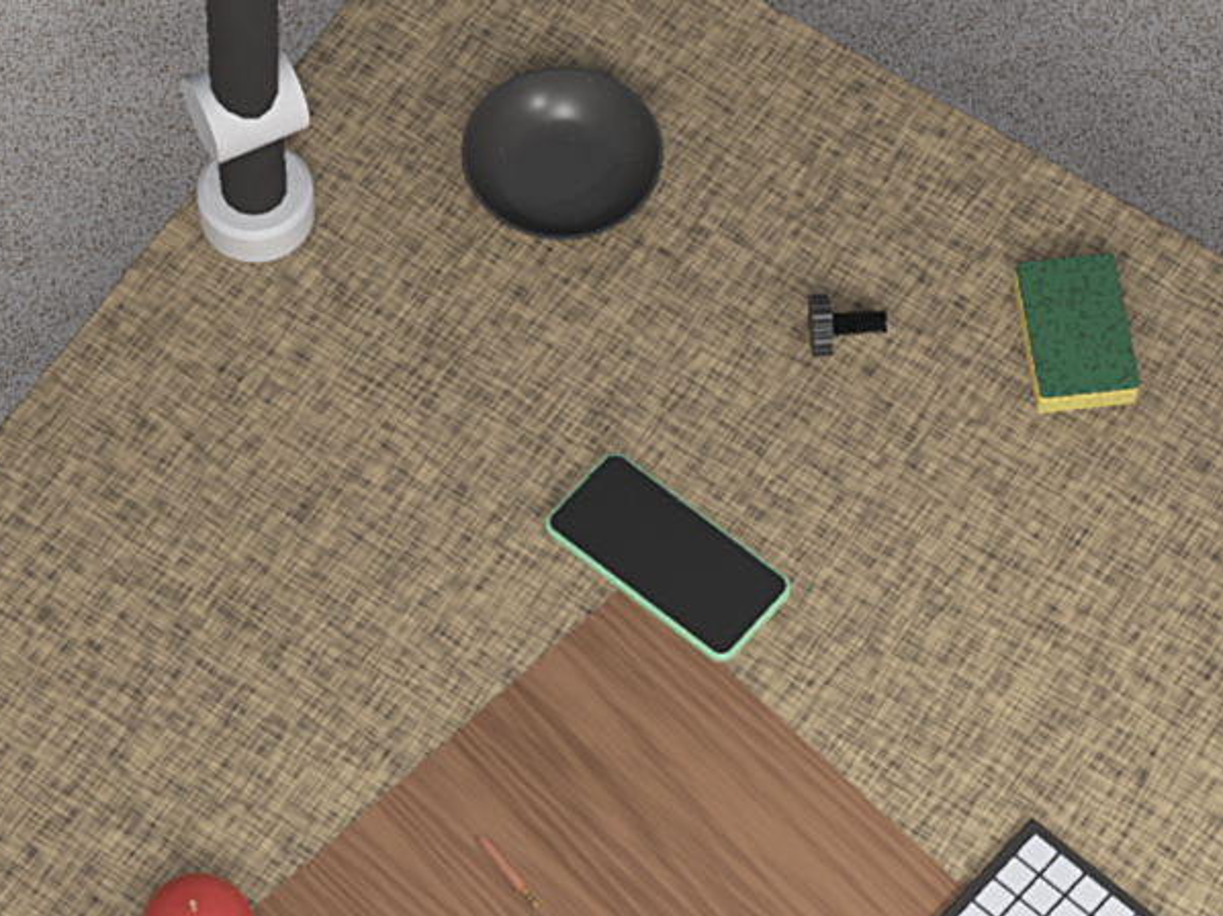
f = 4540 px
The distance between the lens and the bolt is 276 centimeters.
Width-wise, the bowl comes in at 12 centimeters.
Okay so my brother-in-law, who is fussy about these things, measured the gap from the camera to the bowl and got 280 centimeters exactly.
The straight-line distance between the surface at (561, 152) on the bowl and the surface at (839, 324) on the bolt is 21 centimeters.
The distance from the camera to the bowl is 280 centimeters.
